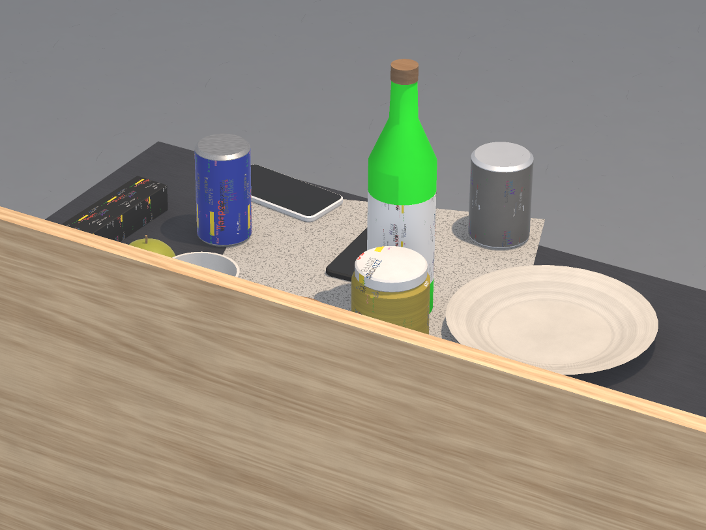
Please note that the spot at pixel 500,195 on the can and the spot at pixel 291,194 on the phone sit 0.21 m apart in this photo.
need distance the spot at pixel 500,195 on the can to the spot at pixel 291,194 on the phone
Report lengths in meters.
0.21 m
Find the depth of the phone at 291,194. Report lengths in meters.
2.01 m
